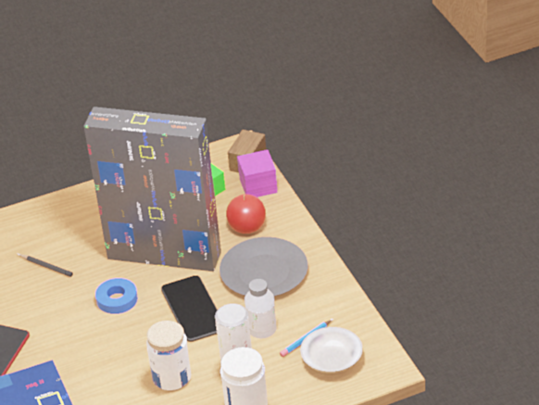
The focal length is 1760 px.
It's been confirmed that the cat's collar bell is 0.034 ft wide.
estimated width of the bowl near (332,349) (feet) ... 0.3
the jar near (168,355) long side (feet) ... 0.4
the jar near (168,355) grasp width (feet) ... 0.2
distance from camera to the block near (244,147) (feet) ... 10.7
